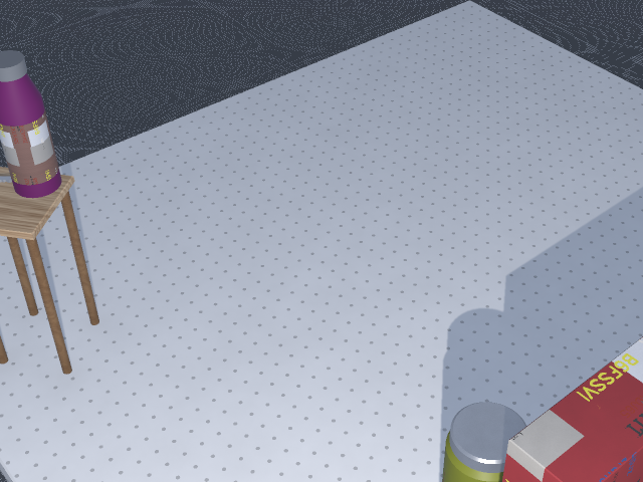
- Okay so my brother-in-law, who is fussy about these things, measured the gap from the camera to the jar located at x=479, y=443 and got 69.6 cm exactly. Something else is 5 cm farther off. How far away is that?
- 74.6 cm
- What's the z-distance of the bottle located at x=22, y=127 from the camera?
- 81.2 cm
